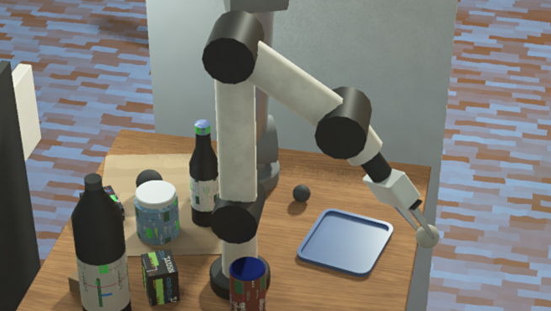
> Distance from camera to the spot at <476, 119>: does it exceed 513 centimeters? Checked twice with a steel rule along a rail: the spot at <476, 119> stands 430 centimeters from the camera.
Nope
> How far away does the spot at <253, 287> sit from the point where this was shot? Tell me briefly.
209 centimeters.
